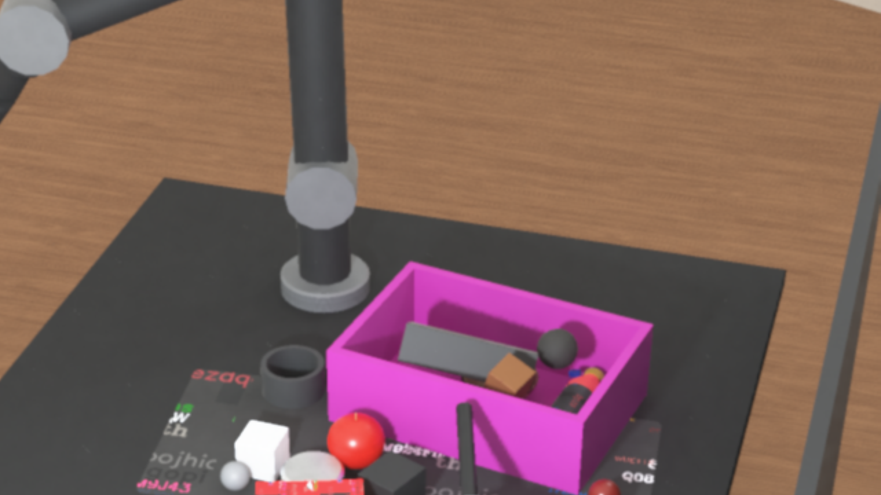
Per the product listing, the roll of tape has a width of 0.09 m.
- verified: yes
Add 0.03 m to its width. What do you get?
It works out to 0.12 m.
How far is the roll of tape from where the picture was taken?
The camera sees the roll of tape at a depth of 2.79 m.
